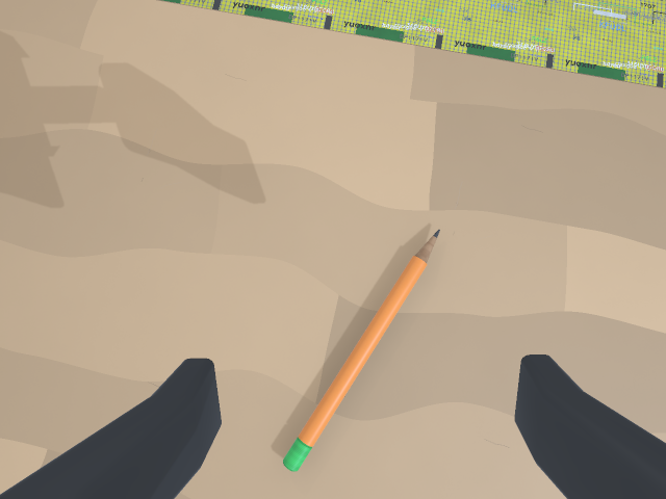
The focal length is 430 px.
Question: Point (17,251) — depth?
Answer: 24 centimeters

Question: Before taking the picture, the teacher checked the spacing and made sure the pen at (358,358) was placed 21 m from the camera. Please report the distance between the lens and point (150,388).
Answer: 22.4 centimeters

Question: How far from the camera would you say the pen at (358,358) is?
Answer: It looks closer to 21.1 centimeters, so I'd double-check that 21 m.

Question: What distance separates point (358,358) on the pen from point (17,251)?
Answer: 18.6 centimeters

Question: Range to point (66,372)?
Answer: 22.8 centimeters

